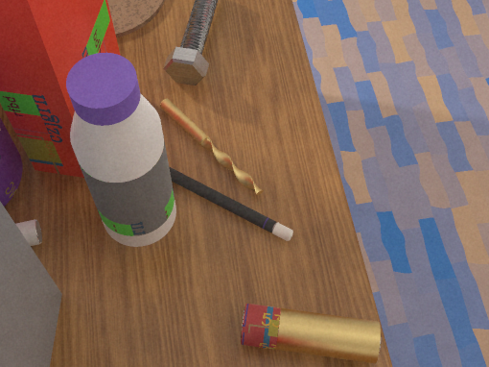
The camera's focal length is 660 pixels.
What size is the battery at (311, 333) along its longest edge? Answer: About 3 in.
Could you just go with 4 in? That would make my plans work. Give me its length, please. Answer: About 3 in.
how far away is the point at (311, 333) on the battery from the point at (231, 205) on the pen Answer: About 4 in.
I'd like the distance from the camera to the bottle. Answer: About 12 in.
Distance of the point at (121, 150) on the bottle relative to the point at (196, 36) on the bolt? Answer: About 6 in.
